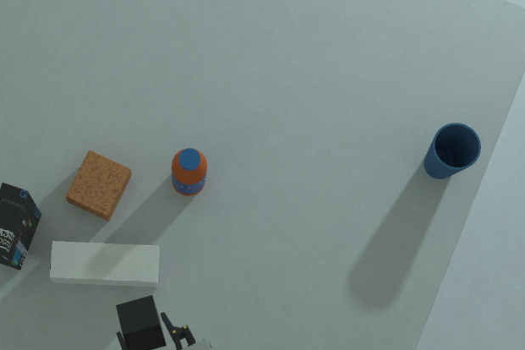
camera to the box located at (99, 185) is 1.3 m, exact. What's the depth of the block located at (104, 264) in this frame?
about 1.27 m
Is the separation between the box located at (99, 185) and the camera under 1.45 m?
yes
